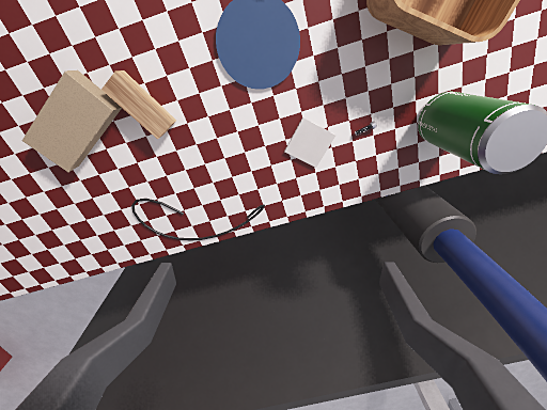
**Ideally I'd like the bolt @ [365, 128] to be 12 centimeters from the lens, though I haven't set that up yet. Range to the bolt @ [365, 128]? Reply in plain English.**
Seen from the camera, the bolt @ [365, 128] lies at a depth of 36 centimeters.

